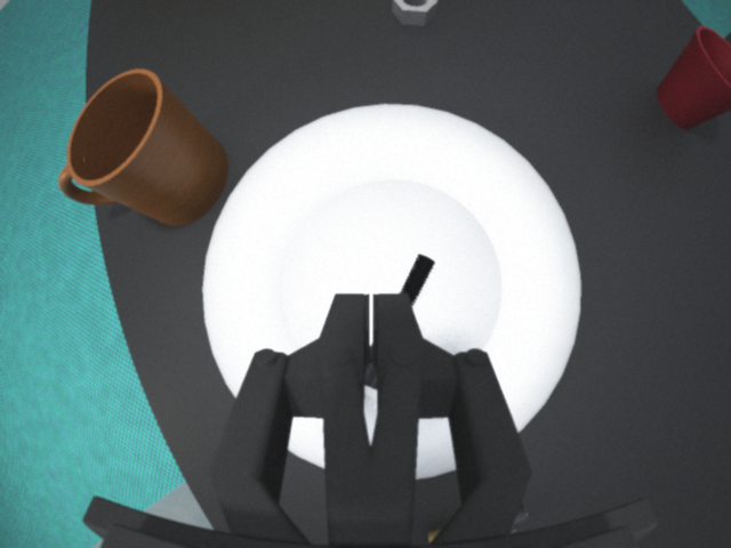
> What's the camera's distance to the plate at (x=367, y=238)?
The distance between the lens and the plate at (x=367, y=238) is 8.5 inches.
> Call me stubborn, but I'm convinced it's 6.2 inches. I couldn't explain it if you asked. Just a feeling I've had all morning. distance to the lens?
The distance between the lens and the plate at (x=367, y=238) is 8.5 inches.
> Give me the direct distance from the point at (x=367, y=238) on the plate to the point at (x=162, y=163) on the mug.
The Euclidean distance from the point at (x=367, y=238) on the plate to the point at (x=162, y=163) on the mug measures 5 inches.
